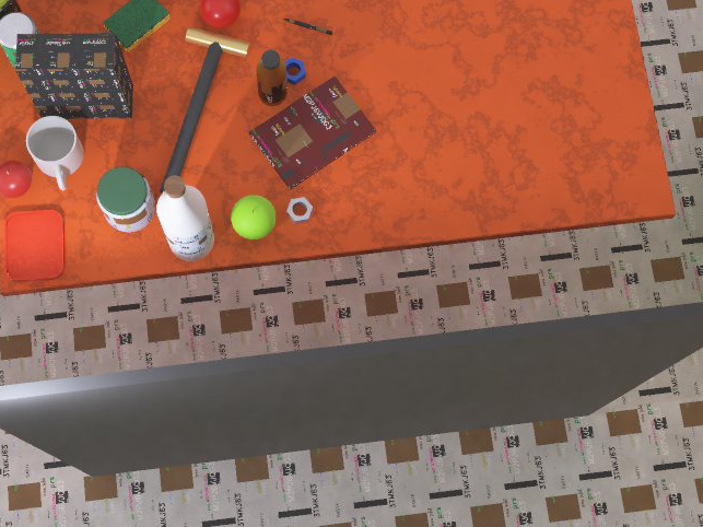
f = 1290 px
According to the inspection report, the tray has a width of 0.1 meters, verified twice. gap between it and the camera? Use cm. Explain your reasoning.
Physical size = 10.0 cm (as stated)
Endpoints: (4, 246), (63, 246)
Size in pixels = 63 - 4 = 59 px
Depth = focal length * physical size / size in pixels = 1290 * 10.0 / 59 = 218.6 cm
